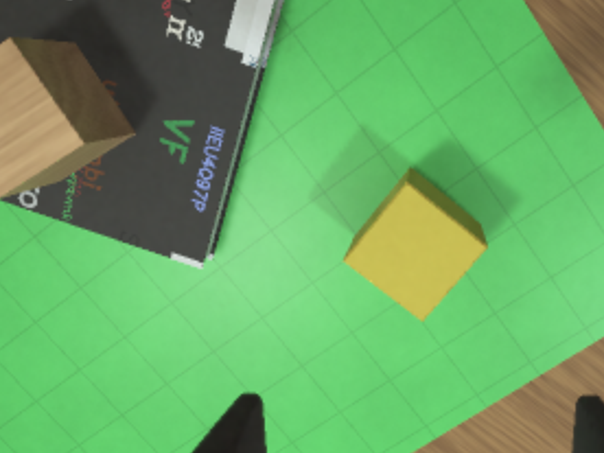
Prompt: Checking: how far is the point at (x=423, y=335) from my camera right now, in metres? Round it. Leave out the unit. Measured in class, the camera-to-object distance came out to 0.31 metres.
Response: 0.31

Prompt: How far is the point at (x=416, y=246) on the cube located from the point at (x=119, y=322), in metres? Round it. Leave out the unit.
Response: 0.17

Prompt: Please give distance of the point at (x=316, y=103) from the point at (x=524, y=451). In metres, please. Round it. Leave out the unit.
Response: 0.21

